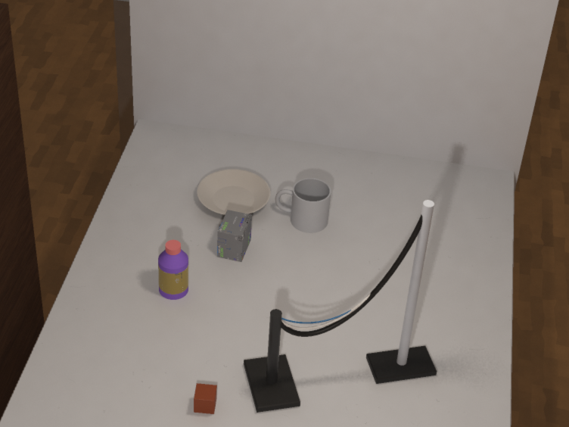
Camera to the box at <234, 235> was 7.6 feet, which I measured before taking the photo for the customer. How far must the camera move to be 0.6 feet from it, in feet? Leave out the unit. 7
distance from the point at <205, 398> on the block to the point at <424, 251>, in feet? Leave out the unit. 1.5
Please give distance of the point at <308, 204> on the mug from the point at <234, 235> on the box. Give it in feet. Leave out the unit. 0.6
